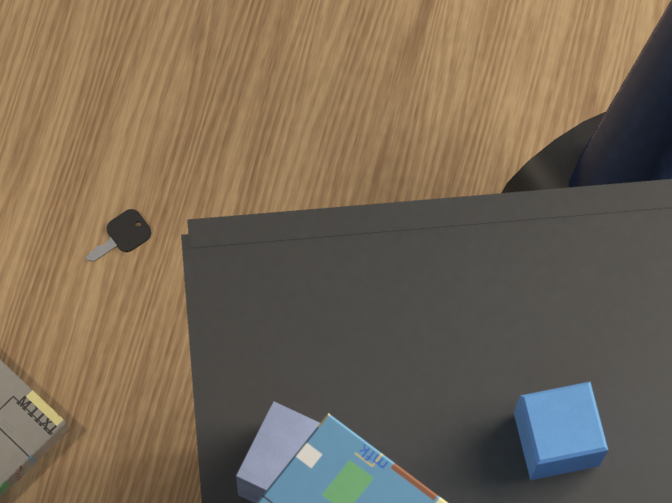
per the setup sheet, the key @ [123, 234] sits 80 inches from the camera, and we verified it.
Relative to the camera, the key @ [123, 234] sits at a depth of 80 inches.
